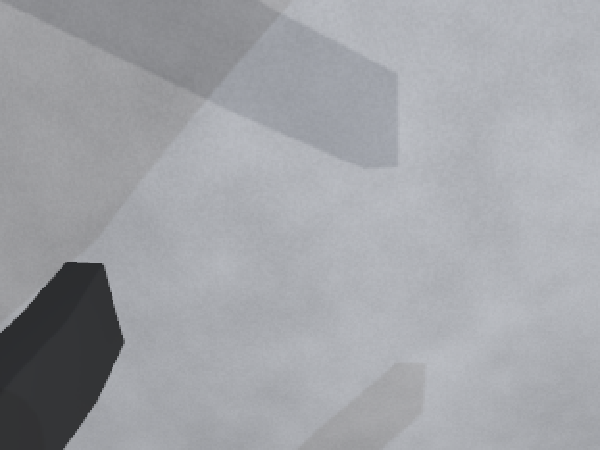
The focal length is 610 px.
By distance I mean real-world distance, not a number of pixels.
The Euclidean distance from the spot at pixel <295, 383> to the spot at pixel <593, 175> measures 94 mm.
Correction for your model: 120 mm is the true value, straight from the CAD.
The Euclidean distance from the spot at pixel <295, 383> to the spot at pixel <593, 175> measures 120 mm.
